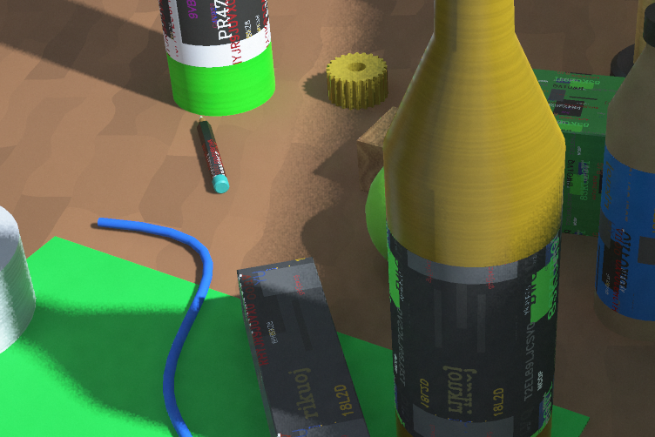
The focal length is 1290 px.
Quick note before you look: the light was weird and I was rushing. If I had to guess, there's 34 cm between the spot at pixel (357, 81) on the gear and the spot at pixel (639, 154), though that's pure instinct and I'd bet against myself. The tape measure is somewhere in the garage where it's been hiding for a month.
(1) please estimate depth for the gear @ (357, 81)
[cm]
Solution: Looks like 91.7 cm.
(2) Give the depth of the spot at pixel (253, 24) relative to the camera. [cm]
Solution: The spot at pixel (253, 24) sits about 90.7 cm away.
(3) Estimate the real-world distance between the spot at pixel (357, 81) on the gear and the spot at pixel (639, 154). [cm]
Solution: About 31.4 cm apart.
